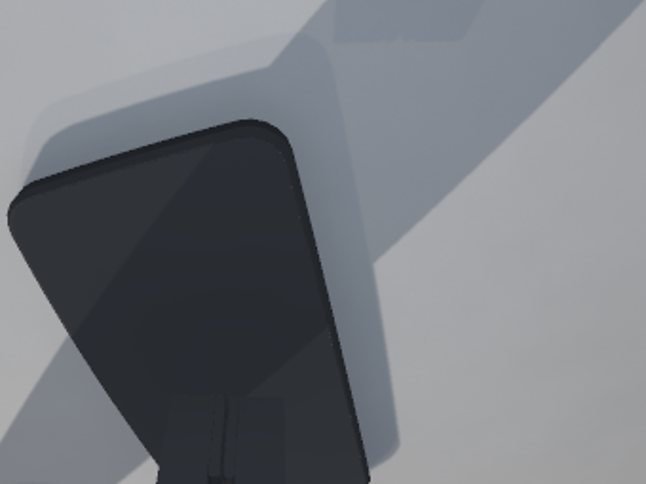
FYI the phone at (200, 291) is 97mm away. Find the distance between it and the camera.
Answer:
97mm
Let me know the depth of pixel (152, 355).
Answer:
around 105mm
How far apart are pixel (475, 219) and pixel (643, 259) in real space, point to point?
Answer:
around 52mm
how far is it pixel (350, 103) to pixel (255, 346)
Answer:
around 53mm
